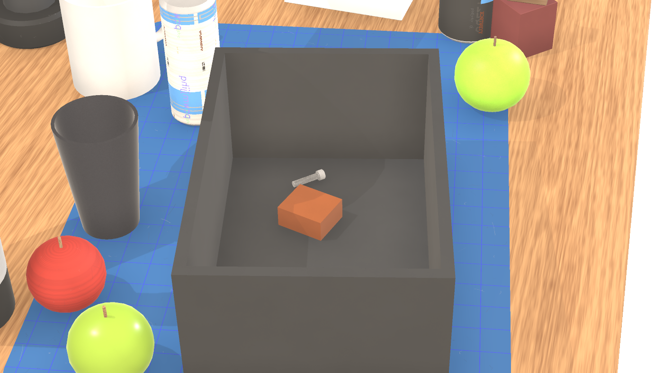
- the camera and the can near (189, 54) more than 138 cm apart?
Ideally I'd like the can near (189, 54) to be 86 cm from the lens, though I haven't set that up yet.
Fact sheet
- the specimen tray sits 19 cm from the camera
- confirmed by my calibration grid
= no
